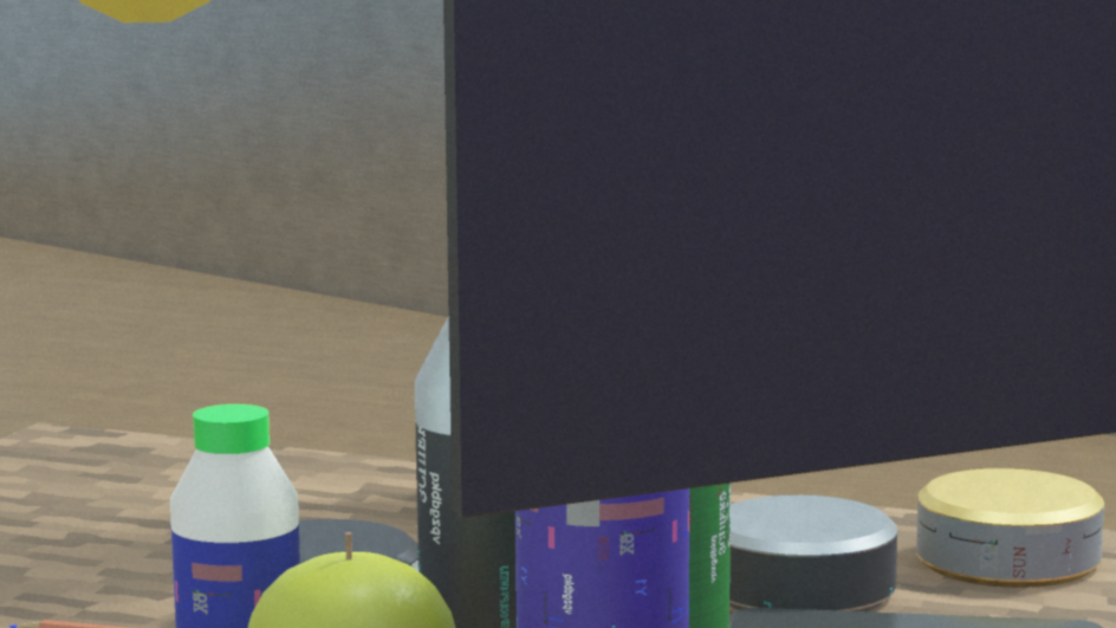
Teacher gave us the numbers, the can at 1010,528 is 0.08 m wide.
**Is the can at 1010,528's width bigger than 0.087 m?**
no

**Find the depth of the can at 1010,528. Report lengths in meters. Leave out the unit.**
1.158

